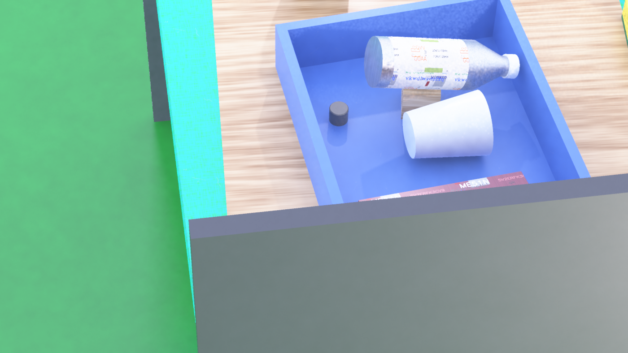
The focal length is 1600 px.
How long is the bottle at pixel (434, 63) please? About 19 cm.
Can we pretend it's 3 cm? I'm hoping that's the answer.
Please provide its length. About 19 cm.
